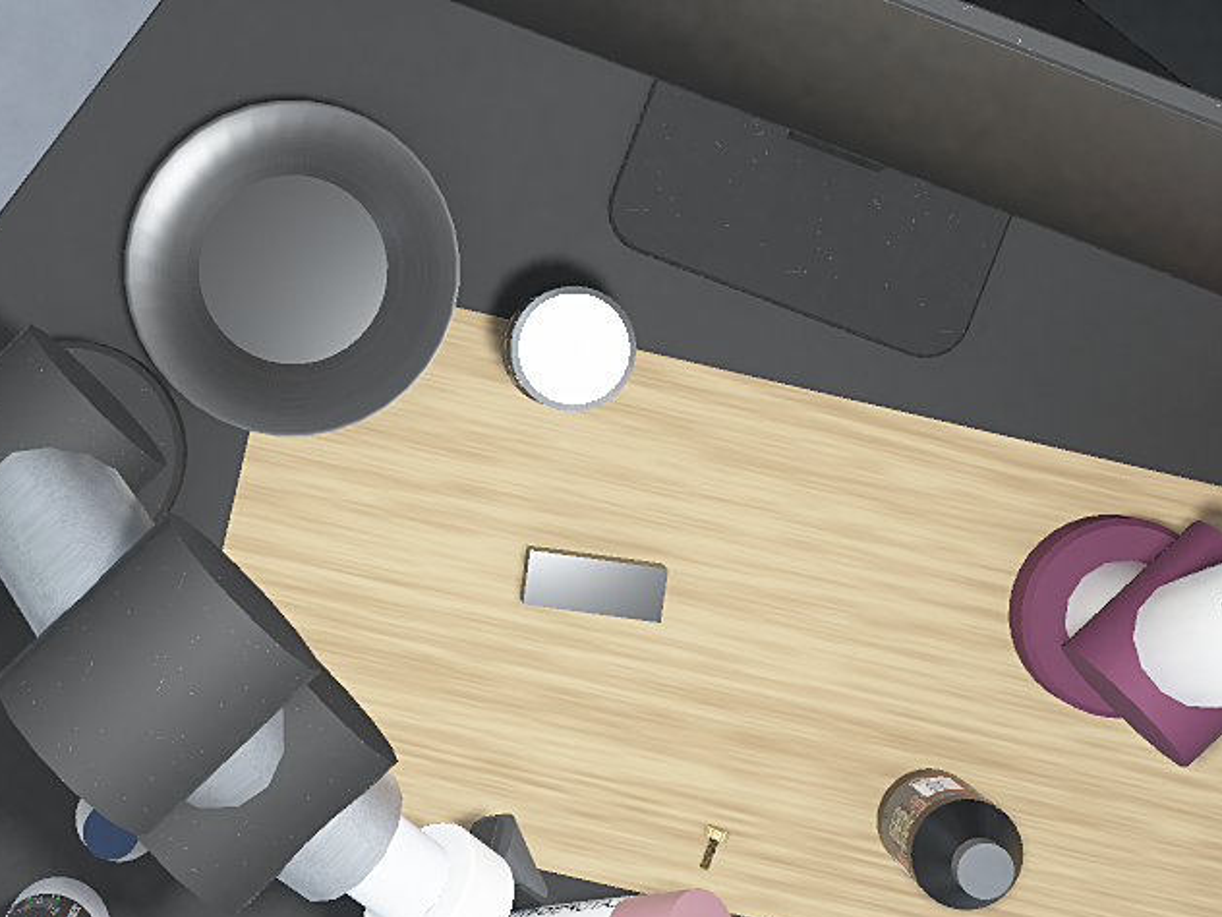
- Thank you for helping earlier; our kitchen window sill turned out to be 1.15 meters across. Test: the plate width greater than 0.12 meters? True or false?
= True.
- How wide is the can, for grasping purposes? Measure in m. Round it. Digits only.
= 0.07
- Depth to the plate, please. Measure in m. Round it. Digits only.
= 1.29
